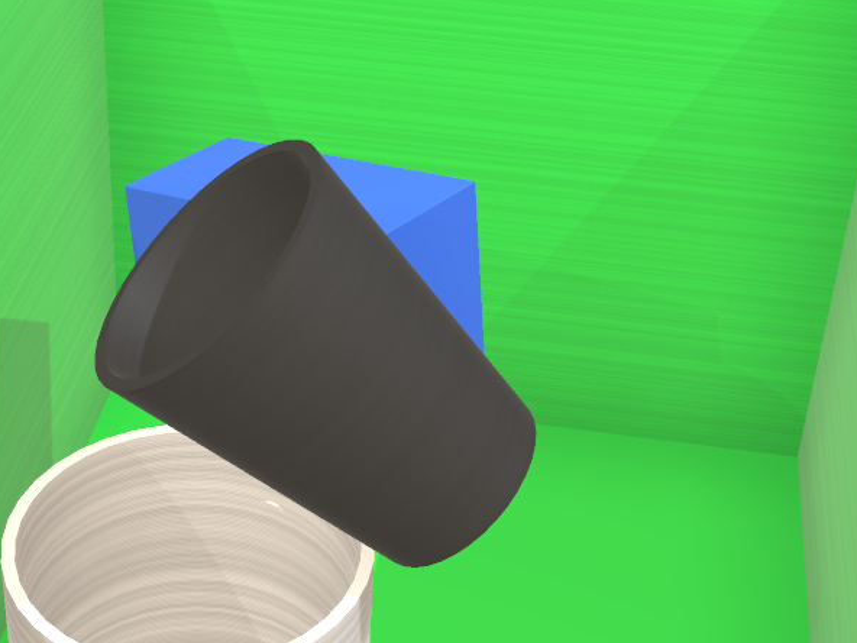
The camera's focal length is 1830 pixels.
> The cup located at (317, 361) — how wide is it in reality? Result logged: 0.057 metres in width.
You said it's 0.057 metres.
